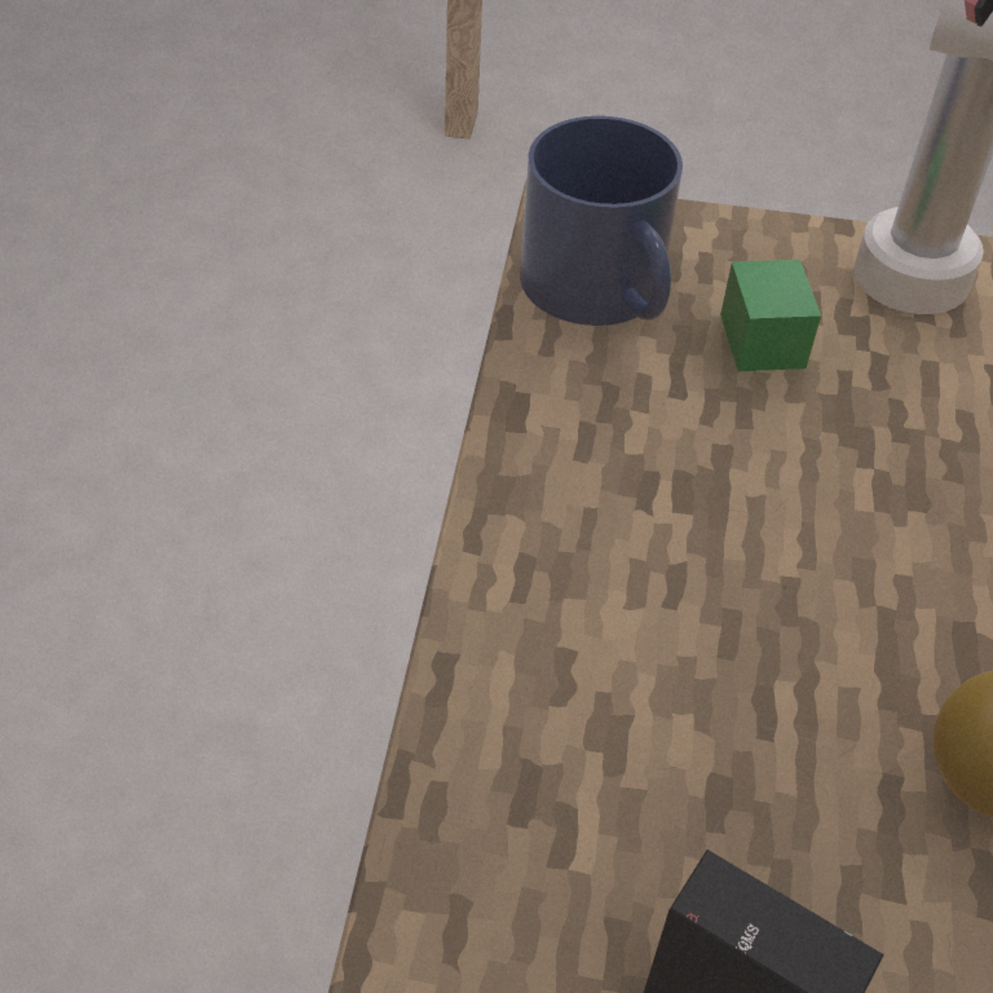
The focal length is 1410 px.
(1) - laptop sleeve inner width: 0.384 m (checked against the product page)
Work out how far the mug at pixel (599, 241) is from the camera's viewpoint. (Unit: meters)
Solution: 0.806 m
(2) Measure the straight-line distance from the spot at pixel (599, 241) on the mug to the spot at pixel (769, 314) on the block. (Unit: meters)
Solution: 0.105 m
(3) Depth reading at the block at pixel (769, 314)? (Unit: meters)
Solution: 0.8 m
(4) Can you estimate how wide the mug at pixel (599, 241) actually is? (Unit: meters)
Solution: 0.086 m
